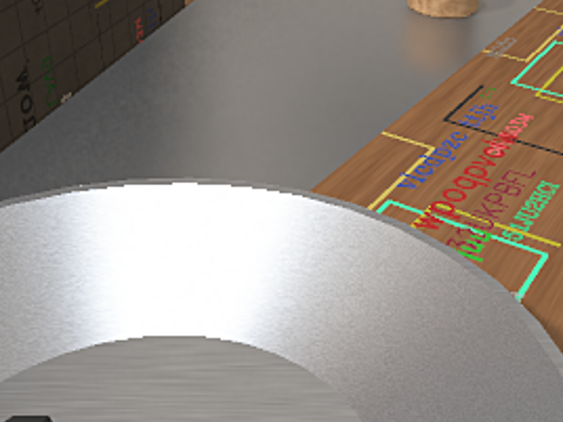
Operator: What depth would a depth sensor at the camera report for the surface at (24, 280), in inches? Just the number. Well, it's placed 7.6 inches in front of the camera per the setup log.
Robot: 7.6
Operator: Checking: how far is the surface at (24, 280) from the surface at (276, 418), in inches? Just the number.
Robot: 2.6
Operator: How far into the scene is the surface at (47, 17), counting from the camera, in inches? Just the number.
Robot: 25.3
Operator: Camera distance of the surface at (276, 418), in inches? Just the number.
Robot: 6.7
